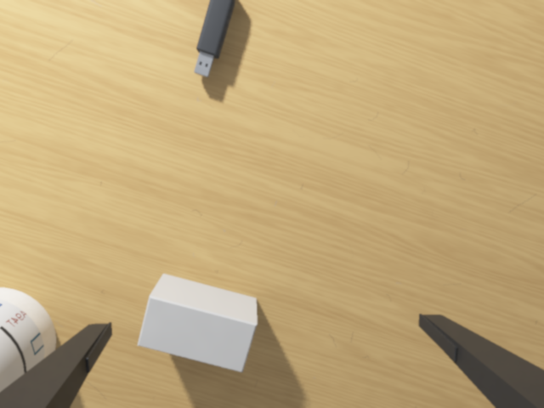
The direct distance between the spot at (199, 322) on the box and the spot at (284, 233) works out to 7 cm.
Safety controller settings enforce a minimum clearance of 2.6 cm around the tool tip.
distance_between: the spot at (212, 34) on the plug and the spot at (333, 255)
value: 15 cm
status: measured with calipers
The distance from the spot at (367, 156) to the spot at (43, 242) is 21 cm.
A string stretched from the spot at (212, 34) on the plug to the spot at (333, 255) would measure 15 cm.
